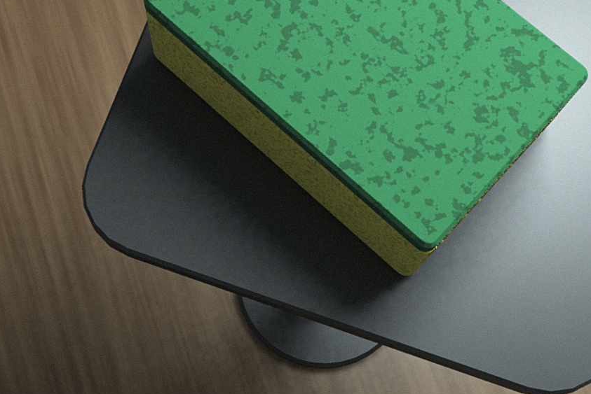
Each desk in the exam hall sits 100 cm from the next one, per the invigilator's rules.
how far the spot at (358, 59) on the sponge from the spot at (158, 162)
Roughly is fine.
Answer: 7 cm.
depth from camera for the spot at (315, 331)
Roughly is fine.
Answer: 53 cm.
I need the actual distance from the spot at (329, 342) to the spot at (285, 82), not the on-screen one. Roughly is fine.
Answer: 30 cm.
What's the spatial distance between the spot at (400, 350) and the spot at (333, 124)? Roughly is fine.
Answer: 7 cm.
